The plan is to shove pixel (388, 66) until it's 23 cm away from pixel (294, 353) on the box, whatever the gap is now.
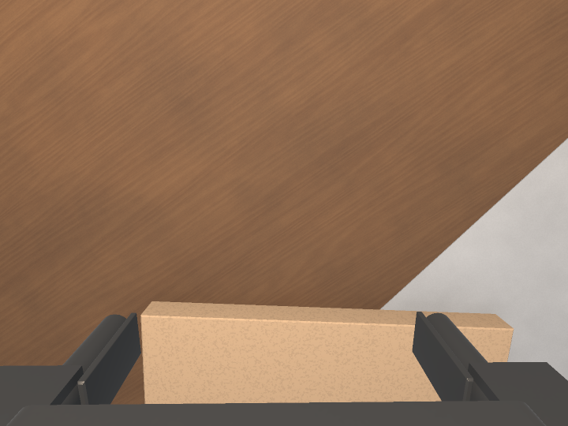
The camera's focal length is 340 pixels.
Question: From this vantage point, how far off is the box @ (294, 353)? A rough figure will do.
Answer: 22 cm

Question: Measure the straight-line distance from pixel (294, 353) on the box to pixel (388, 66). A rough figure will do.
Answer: 19 cm

